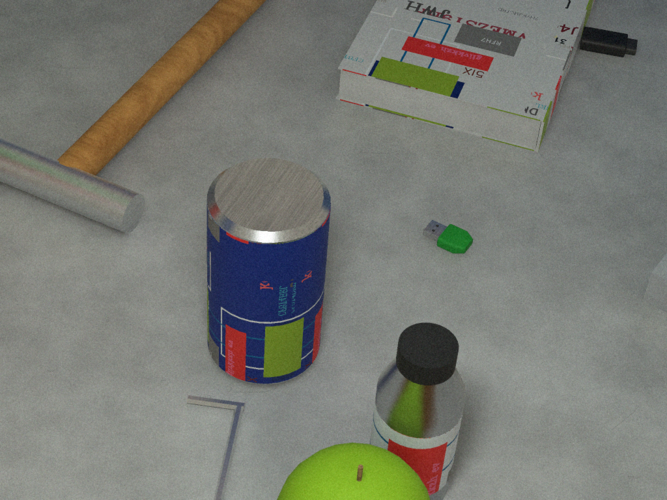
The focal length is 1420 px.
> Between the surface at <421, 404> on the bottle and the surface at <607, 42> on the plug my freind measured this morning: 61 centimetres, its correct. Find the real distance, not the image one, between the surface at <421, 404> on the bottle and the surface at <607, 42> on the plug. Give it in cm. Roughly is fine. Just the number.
61
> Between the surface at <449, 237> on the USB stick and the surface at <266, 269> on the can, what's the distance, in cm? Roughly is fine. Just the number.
26
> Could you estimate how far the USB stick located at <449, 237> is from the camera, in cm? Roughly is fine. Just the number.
122
